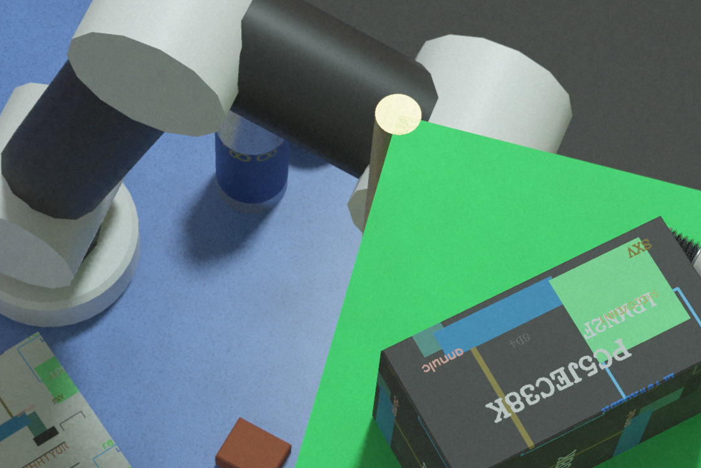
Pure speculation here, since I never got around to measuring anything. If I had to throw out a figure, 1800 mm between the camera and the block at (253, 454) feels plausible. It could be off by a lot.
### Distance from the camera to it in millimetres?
Its depth is about 1542 mm.

